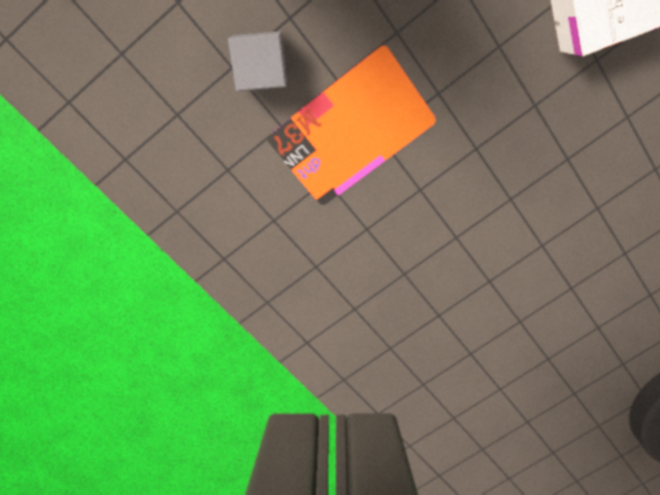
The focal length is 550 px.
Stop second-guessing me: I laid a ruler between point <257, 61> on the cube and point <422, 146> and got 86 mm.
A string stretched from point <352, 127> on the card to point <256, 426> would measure 848 mm.
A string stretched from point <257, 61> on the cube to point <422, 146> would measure 86 mm.
